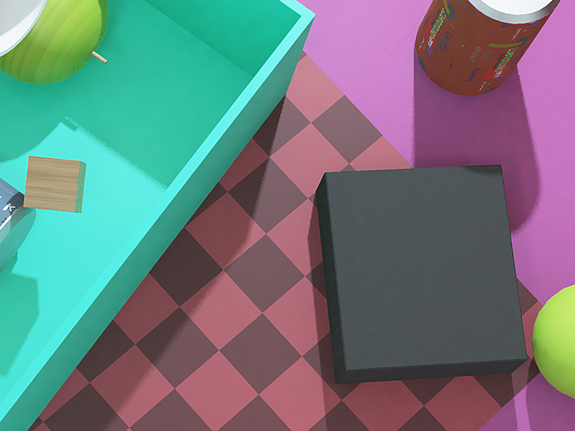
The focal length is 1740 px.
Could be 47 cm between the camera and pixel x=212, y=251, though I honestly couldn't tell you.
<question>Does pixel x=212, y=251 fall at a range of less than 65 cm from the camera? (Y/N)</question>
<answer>N.</answer>
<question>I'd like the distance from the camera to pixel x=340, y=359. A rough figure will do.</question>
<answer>About 102 cm.</answer>
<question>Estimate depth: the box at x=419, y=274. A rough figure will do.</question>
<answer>About 103 cm.</answer>
